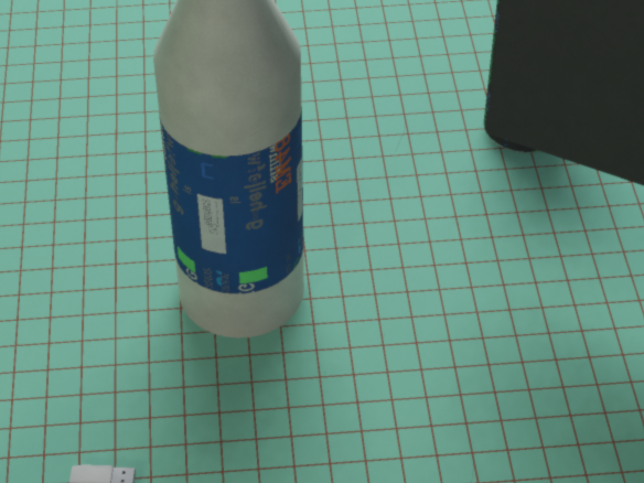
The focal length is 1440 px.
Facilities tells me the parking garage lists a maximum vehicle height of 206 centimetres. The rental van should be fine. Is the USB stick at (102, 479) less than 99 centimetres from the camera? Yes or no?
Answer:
yes
